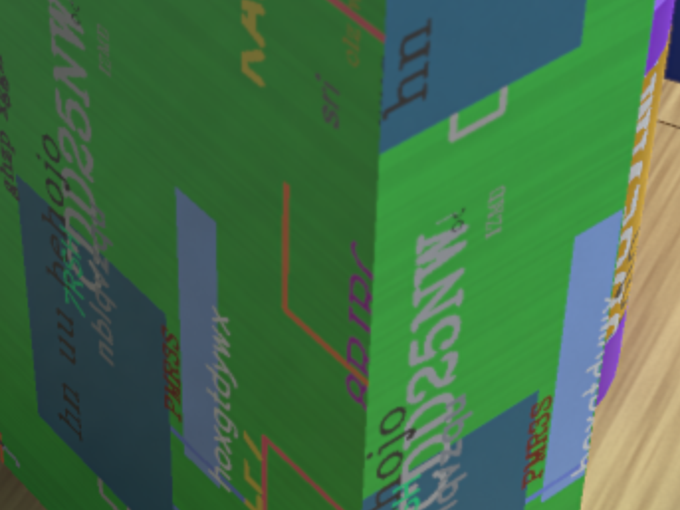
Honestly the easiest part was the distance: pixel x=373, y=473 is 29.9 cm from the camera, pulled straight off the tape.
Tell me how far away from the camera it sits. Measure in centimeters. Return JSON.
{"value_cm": 29.9}
